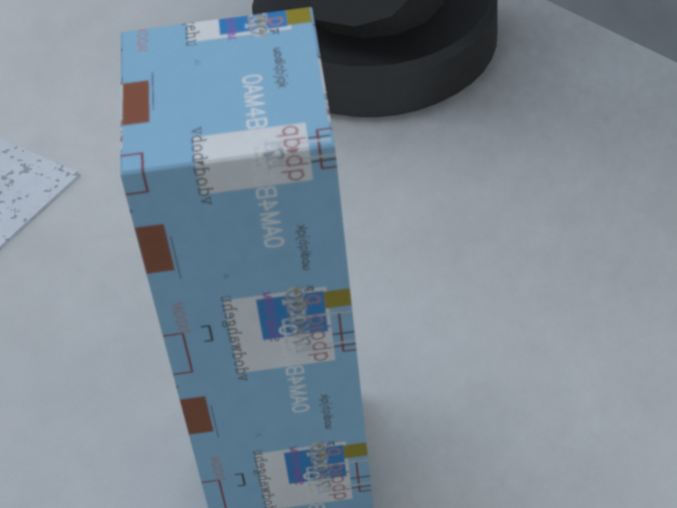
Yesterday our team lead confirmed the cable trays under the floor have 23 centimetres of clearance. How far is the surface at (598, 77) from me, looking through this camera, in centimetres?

74.3 centimetres

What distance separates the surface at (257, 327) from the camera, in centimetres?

45.6 centimetres

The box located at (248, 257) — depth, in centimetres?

43.2 centimetres

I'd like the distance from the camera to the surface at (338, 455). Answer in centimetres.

51.4 centimetres

